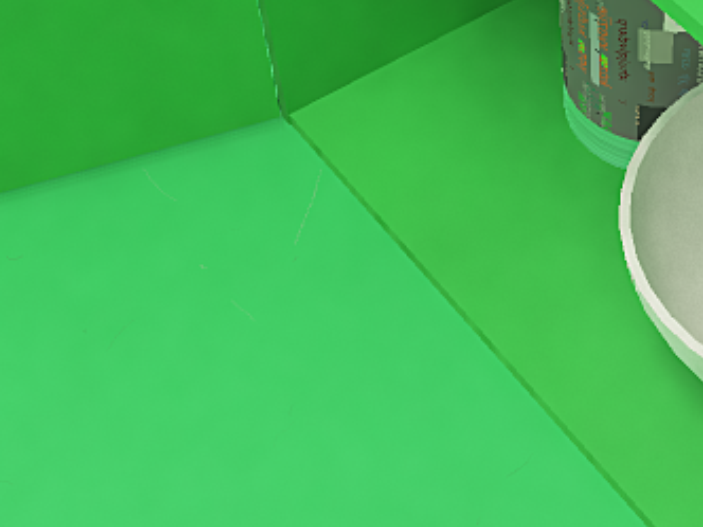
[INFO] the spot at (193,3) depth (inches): 22.8
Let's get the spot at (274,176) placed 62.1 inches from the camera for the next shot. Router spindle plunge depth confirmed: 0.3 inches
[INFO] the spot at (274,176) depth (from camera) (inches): 24.1
